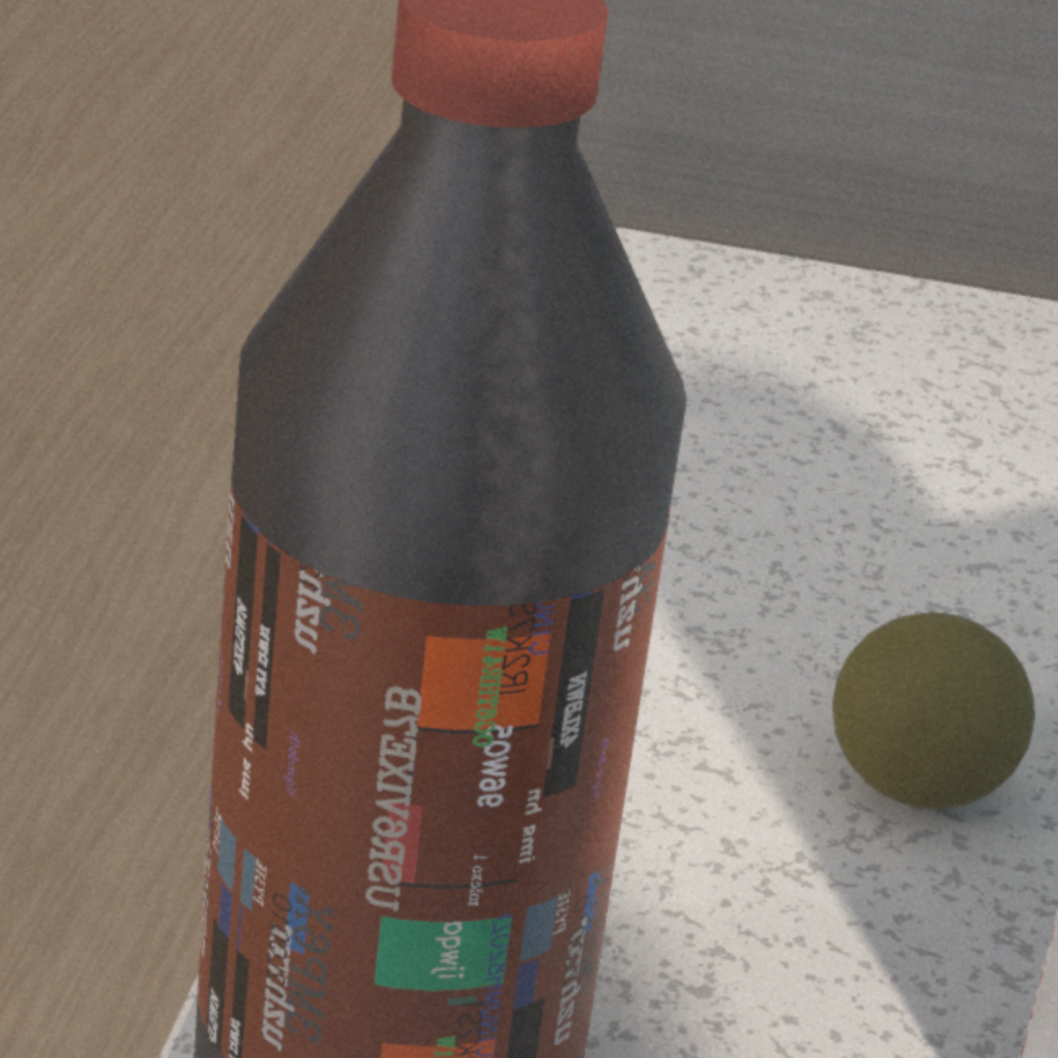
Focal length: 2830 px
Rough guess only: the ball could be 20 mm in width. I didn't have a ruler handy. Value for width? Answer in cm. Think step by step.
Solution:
Depth ~ 56.4 cm
Edge pixels: (832, 711), (1034, 711)
Apparent size = 1034 - 832 = 202 px
Physical size = depth * apparent size / focal length = 56.4 * 202 / 2830 = 4.0 cm
